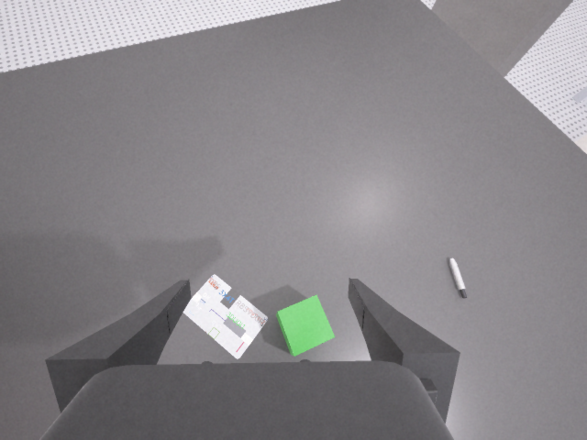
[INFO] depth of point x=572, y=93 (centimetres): 197
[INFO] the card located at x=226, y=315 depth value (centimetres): 31
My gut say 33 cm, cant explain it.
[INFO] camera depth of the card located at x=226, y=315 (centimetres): 31
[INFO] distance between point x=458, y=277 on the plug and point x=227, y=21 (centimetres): 231
